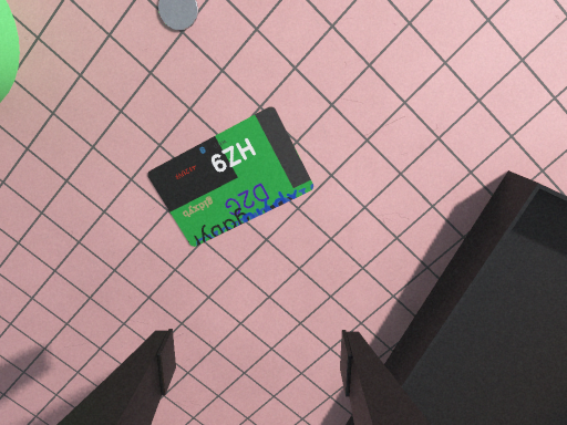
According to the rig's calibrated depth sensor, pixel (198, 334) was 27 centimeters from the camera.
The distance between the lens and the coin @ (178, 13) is 20.8 centimeters.
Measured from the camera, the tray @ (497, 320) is 25.3 centimeters away.
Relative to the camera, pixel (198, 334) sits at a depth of 27 centimeters.
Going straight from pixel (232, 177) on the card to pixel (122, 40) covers 9.4 centimeters.
